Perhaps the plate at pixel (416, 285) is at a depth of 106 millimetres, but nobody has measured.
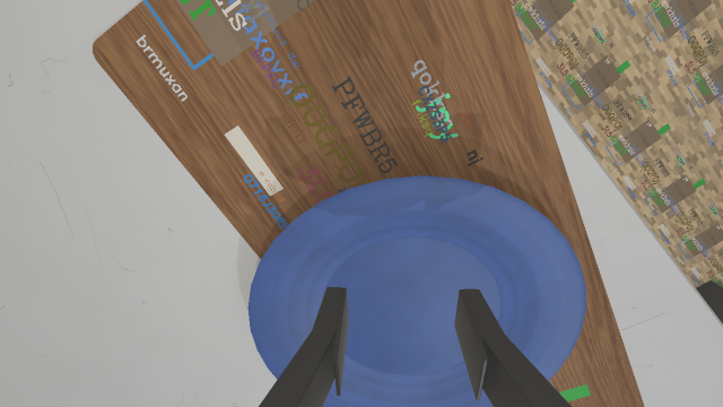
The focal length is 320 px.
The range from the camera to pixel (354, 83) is 182 millimetres.
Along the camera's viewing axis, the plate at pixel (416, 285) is 234 millimetres out.
